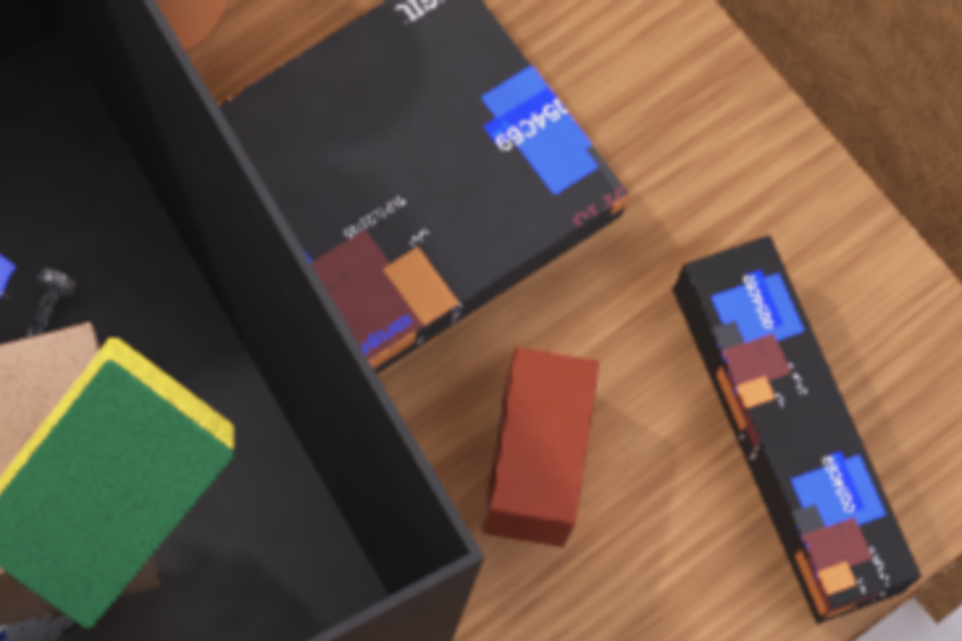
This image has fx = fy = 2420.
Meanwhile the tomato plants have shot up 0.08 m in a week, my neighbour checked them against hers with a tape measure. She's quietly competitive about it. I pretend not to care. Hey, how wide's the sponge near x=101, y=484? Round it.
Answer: 0.07 m
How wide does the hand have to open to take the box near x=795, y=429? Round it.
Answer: 0.05 m
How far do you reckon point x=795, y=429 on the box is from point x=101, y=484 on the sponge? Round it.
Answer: 0.39 m
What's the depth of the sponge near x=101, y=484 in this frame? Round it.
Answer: 1 m
